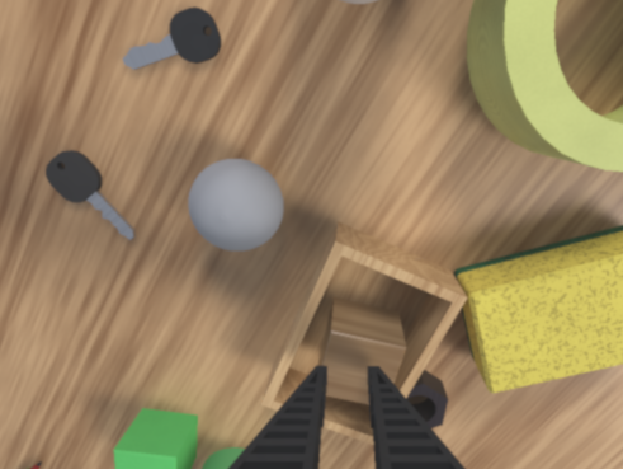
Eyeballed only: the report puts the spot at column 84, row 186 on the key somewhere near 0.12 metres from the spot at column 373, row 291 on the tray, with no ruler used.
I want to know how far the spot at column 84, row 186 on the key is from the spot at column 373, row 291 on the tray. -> Approximately 0.159 metres
